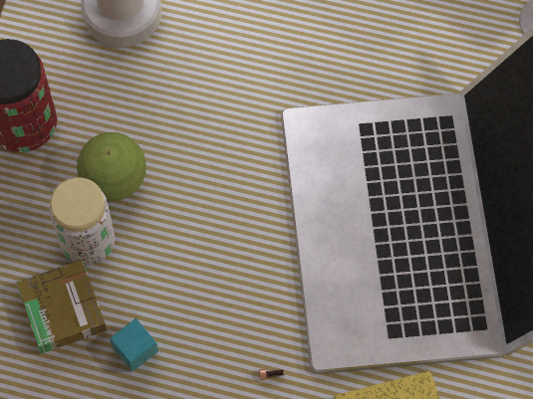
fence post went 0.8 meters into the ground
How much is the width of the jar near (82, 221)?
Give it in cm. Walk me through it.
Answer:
Distance ≈ 160.9 cm
Edge pixels: (54, 228), (109, 214)
Apparent size = √((109 - 54)² + (228 - 214)²) = 57 px
Focal length ≈ 1480 px
Physical size = distance × apparent size / focal length = 160.9 × 57 / 1480 = 6.2 cm
